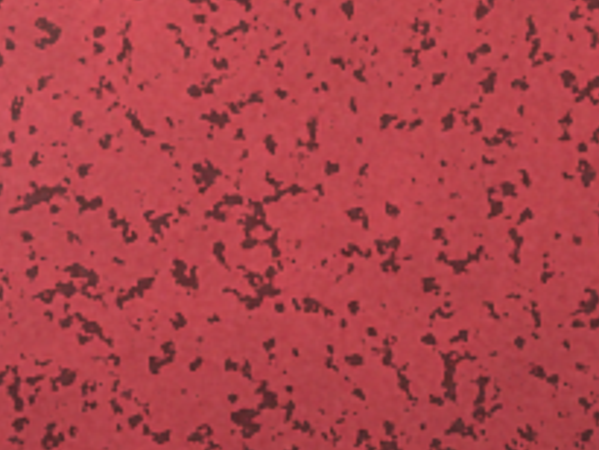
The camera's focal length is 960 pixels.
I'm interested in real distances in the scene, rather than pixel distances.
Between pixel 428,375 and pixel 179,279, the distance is 10 cm.
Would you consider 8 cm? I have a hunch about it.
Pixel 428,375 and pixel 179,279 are 10 cm apart.
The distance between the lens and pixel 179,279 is 36 cm.
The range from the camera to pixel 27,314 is 37 cm.
